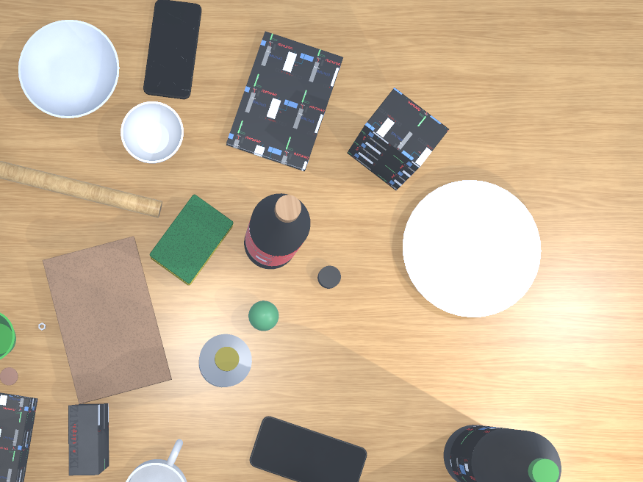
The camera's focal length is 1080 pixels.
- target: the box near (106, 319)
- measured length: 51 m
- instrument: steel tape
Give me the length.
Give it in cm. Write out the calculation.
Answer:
51 m can't be right, so I'll go by the picture.
Depth ≈ 152.3 cm
Edge pixels: (87, 248), (125, 391)
Apparent size = √((125 - 87)² + (391 - 248)²) = 148 px
Physical size = depth · apparent size / focal length = 152.3 · 148 / 1080 = 20.9 cm
